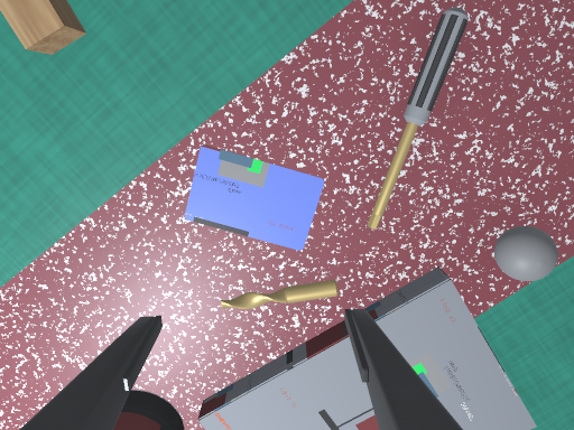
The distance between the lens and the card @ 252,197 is 278 millimetres.
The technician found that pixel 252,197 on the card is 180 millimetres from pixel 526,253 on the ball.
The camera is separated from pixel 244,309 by 303 millimetres.
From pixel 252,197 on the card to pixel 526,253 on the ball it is 180 millimetres.
